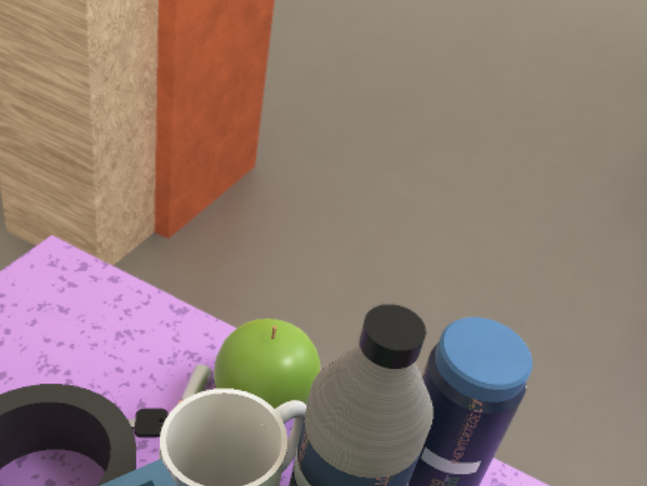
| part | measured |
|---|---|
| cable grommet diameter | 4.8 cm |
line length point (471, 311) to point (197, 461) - 130 cm
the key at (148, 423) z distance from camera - 53 cm
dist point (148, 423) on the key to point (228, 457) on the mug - 8 cm
